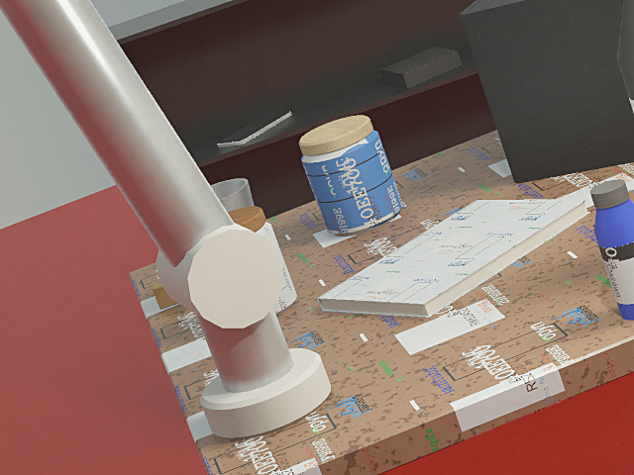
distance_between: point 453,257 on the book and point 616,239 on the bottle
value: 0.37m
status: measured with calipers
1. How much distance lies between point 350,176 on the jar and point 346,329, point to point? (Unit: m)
About 0.34m.
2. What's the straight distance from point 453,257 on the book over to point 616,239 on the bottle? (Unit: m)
0.37m.
